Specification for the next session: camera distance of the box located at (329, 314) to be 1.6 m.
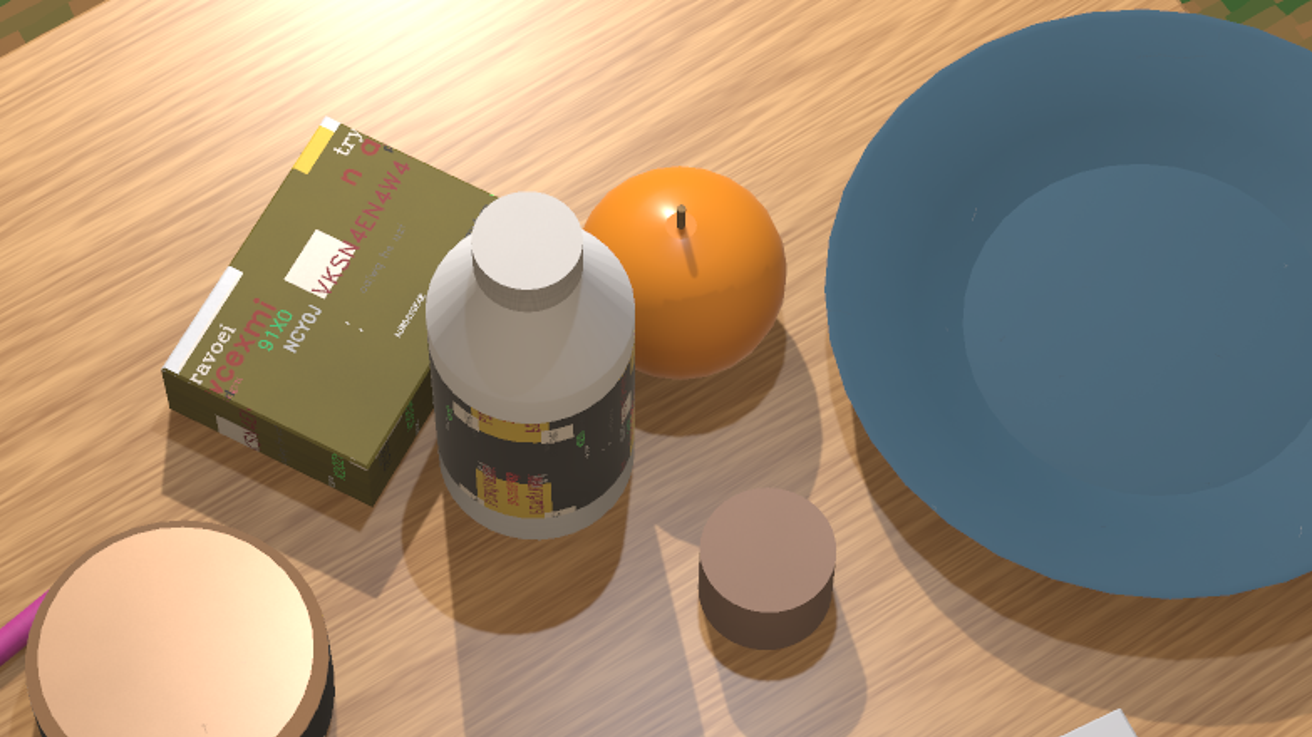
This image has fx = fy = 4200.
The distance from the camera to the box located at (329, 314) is 1.232 m.
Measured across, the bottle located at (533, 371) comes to 0.056 m.
